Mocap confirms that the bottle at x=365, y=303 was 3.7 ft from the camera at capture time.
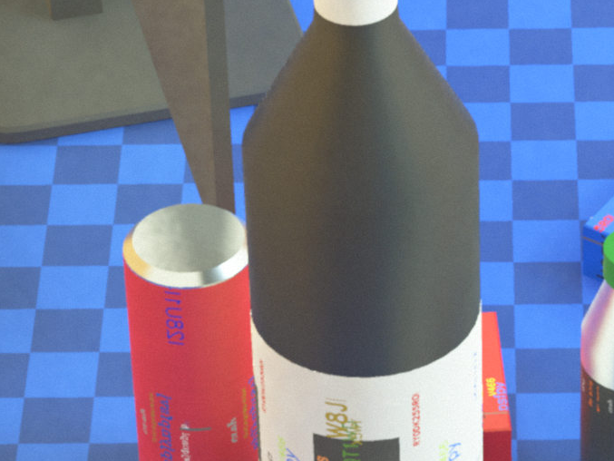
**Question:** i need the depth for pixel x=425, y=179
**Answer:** Roughly 3.6 ft

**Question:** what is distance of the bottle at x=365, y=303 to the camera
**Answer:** 3.7 ft

